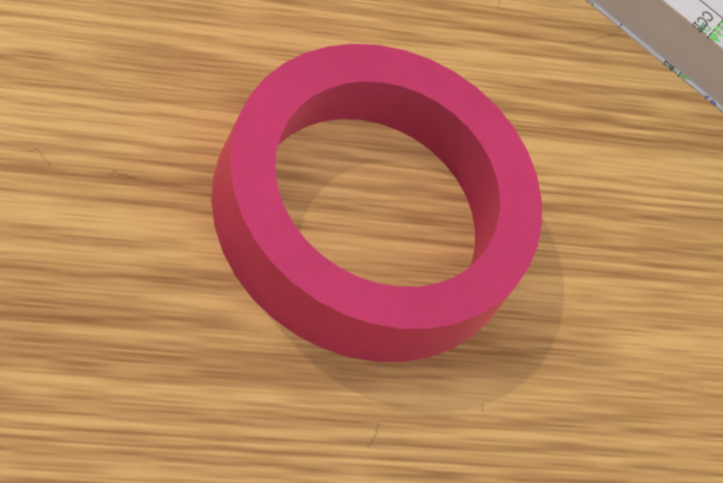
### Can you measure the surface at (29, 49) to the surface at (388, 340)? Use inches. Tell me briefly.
About 6 in apart.

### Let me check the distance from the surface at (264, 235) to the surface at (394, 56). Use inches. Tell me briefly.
roughly 3.5 in

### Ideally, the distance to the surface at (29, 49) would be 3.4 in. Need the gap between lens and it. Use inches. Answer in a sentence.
It's about 30.3 in away.

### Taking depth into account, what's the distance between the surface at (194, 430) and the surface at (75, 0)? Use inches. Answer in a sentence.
They're about 6.2 in apart.

